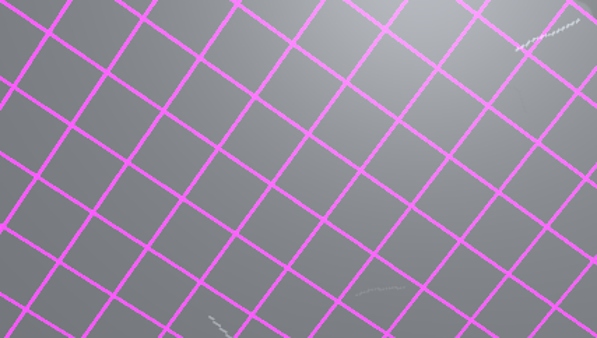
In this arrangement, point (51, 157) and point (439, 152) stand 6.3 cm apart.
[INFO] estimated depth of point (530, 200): 10.2 cm
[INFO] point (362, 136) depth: 10.1 cm
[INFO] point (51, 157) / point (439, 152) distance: 6.3 cm
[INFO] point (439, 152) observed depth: 10.1 cm
